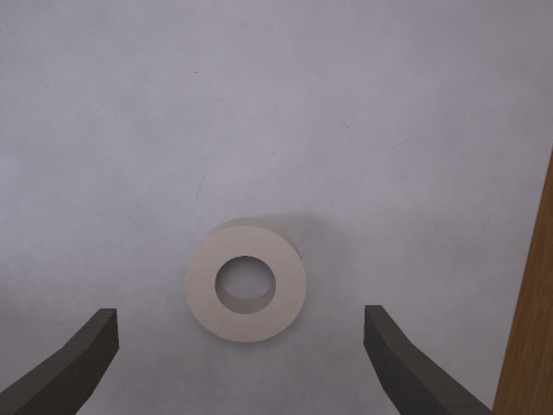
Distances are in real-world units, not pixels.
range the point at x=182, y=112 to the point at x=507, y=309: 214 mm
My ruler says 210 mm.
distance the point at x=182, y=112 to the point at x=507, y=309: 210 mm
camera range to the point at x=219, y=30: 215 mm
